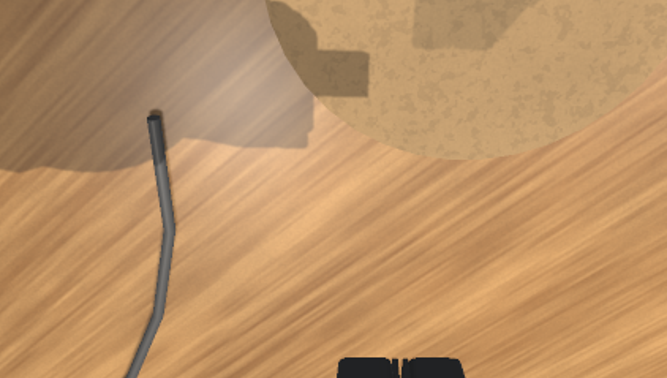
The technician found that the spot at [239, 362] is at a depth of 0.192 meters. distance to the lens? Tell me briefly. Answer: 0.192 meters from the camera.
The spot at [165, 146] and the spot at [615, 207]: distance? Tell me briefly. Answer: 0.105 meters
